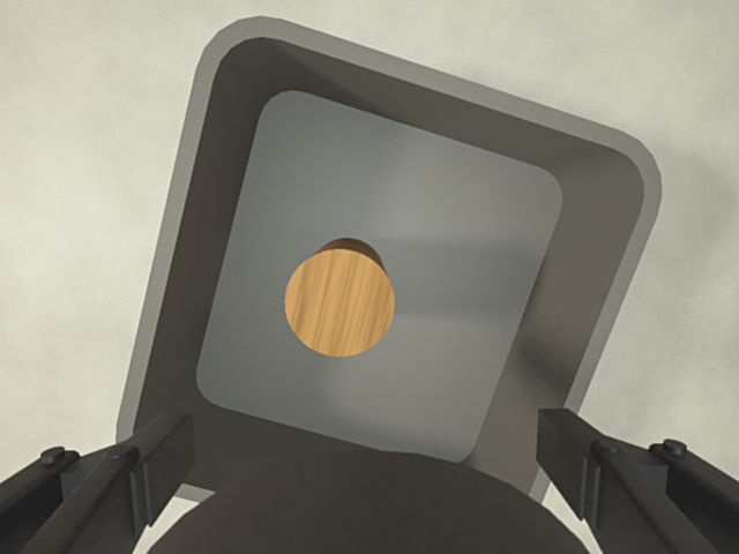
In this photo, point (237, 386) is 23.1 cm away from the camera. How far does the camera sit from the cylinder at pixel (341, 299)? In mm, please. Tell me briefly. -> The camera is 152 mm from the cylinder at pixel (341, 299).
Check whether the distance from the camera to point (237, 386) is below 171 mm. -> no
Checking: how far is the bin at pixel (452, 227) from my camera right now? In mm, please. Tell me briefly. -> The camera is 219 mm from the bin at pixel (452, 227).
